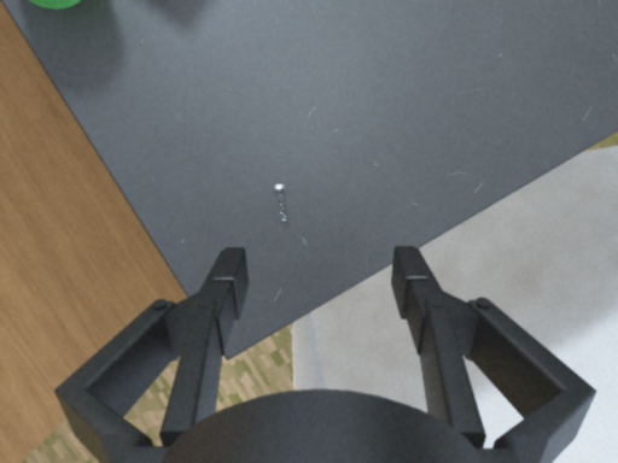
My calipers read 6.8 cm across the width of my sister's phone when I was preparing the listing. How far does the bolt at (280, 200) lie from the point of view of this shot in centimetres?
23.2
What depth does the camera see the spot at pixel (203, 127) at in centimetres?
23
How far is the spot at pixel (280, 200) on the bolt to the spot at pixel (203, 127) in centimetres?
6.2
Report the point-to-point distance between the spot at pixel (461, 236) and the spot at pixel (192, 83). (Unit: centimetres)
80.5
